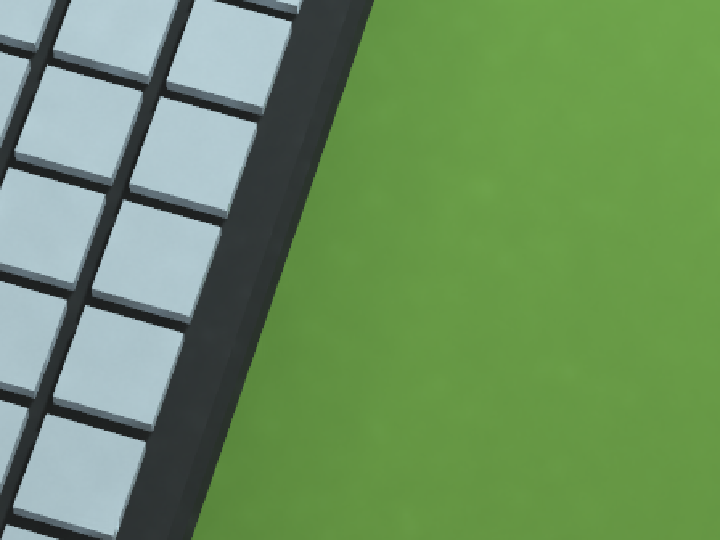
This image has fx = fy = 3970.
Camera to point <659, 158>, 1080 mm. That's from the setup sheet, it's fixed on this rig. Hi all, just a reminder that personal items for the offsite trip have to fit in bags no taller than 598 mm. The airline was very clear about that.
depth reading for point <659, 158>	1080 mm.
